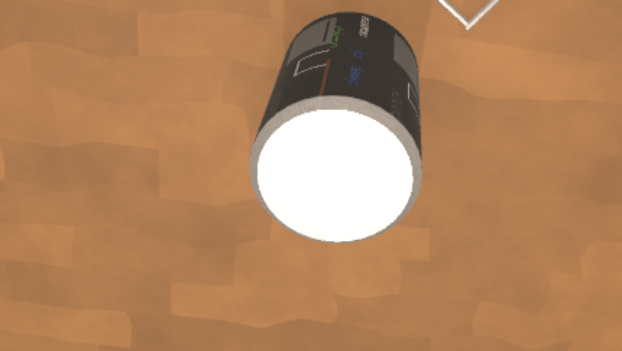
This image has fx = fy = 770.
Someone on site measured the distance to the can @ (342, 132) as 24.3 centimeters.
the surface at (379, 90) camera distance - 25.1 centimeters
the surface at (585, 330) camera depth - 38.5 centimeters
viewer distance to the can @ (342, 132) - 24.3 centimeters
